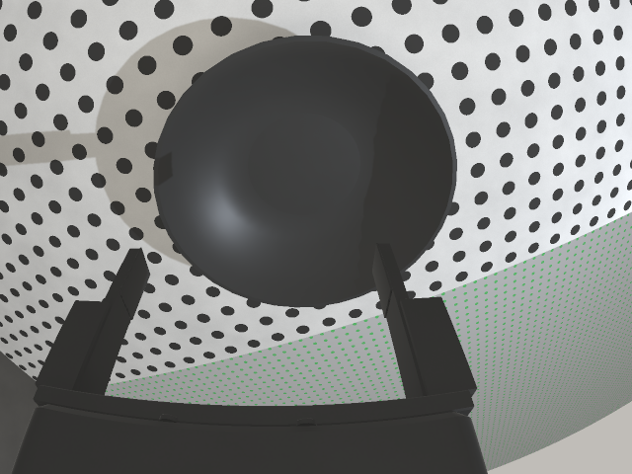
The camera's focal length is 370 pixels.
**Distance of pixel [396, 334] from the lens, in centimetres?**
I'd estimate 11.9 cm.

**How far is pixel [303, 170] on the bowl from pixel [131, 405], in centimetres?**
19.5 cm or so.

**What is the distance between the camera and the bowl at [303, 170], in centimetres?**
I'd estimate 24.9 cm.

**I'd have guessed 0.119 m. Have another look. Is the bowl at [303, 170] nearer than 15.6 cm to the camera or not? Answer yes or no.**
no

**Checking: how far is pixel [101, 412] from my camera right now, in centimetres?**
I'd say 7.7 cm.

